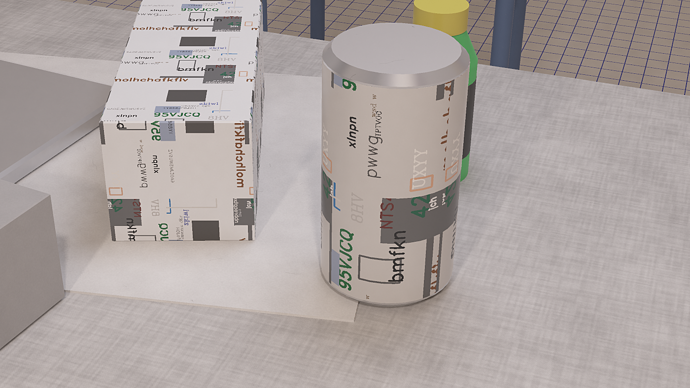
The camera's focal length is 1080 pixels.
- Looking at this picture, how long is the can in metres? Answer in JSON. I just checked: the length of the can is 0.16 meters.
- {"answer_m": 0.16}
